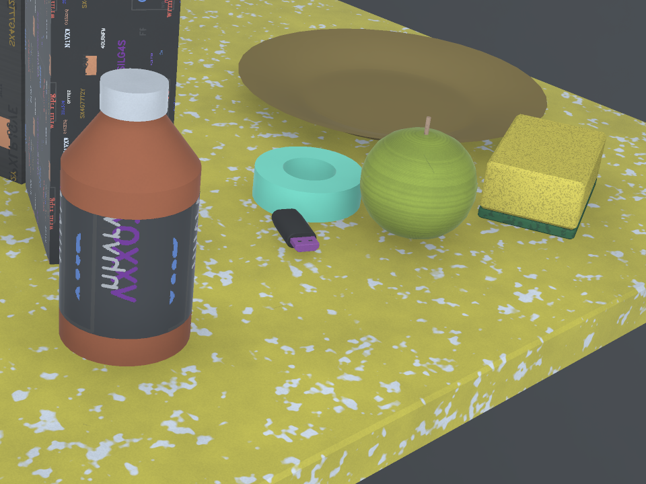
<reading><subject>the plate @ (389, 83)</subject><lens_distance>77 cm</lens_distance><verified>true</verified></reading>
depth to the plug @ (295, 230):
57.7 cm.
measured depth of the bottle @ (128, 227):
45.2 cm.
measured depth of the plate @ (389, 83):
77 cm.
